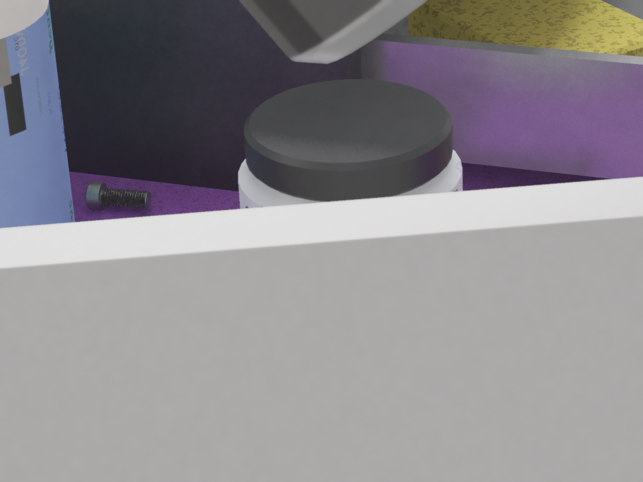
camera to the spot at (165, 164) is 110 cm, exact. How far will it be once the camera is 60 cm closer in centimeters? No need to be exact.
50 cm.
